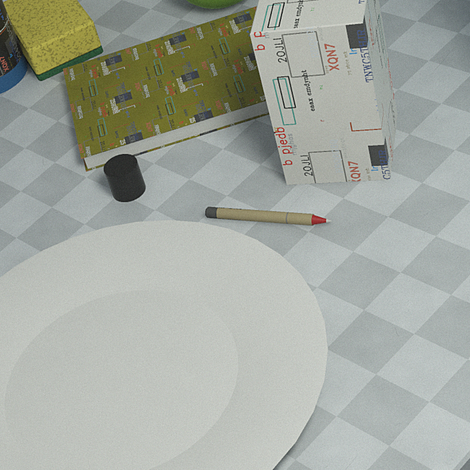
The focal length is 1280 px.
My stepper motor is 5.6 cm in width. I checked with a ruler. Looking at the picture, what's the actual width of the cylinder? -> 2.4 cm
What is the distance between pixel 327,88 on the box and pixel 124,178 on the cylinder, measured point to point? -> 16.2 cm
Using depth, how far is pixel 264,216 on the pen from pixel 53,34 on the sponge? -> 28.4 cm
